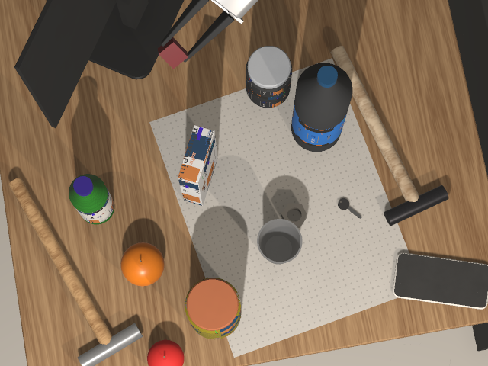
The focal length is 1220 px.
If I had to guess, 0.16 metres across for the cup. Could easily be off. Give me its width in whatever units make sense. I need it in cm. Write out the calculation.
Distance from the camera ≈ 201.5 cm
Opposite edges: (264, 225), (295, 257)
Span in pixels = √((295 − 264)² + (257 − 225)²) = 45 px
Real span = distance from the camera × span in pixels ÷ focal length = 201.5 × 45 ÷ 1220 = 7.4 cm
